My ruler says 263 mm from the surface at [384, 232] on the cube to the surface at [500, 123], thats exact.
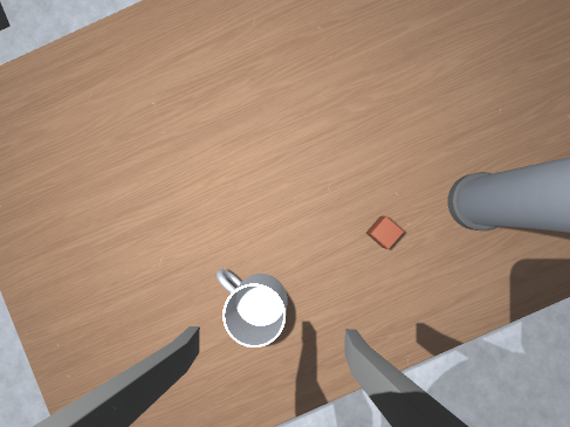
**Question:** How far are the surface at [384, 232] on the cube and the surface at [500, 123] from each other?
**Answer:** 263 mm

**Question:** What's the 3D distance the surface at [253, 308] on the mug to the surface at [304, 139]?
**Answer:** 282 mm

